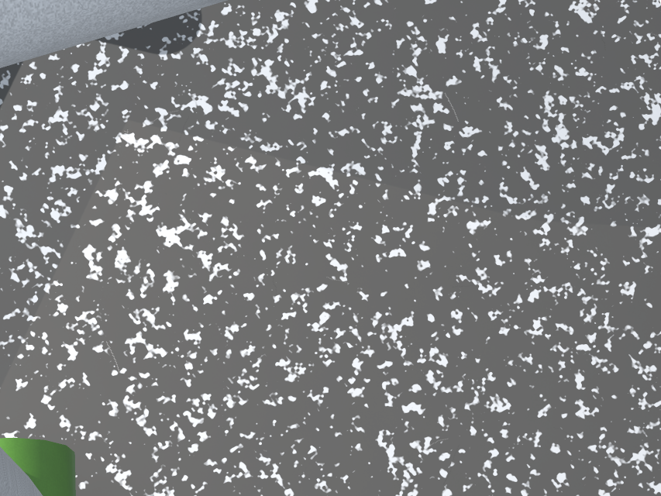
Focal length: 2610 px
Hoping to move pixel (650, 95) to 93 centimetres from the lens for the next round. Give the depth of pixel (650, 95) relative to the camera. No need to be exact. 126 centimetres
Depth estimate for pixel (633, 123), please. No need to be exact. 126 centimetres
